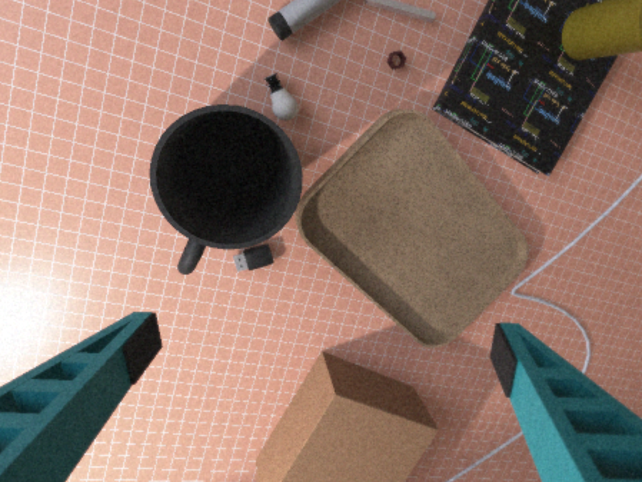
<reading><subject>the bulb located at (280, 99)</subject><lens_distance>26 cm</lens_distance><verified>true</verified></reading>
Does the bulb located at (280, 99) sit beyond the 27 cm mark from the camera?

no

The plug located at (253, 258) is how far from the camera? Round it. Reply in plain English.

In camera coordinates, the plug located at (253, 258) has a depth of 30 cm.

